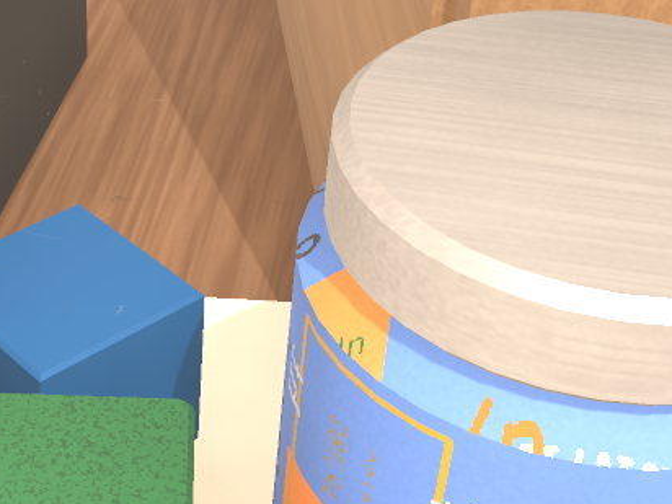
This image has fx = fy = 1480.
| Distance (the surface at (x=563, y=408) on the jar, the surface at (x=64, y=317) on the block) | 105 mm |
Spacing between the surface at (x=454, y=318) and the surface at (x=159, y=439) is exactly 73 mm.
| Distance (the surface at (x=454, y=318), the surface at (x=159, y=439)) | 73 mm |
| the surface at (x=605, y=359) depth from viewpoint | 162 mm |
